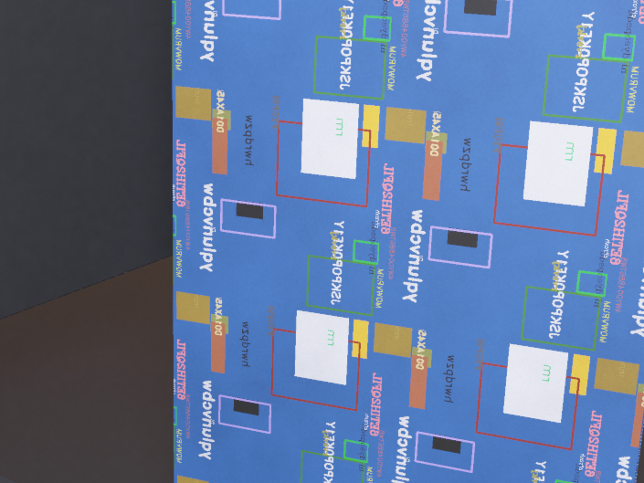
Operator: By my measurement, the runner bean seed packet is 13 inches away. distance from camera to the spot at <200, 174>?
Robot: ~17 inches.
